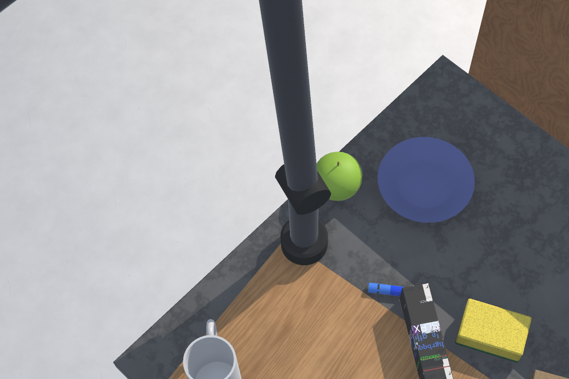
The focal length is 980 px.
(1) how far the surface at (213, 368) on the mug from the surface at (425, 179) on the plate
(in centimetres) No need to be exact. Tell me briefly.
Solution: approx 43 cm
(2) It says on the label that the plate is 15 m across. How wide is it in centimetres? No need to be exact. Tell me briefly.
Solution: It looks closer to 15 cm, so I'd double-check that 15 m.
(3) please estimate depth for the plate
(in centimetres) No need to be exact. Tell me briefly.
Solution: I'd say 149 cm.
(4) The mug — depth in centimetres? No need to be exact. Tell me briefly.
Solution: Its depth is about 136 cm.
